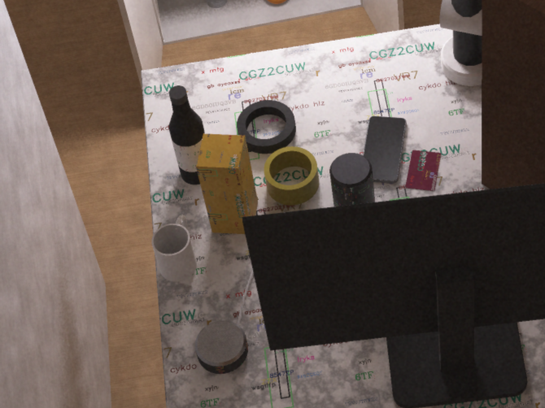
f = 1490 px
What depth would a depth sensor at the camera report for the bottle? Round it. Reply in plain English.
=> Maybe 259 cm.
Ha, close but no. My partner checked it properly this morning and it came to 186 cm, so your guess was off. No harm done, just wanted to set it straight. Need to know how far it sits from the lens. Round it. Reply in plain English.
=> 186 cm from the camera.
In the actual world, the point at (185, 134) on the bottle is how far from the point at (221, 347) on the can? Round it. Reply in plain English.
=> It comes to 27 cm.
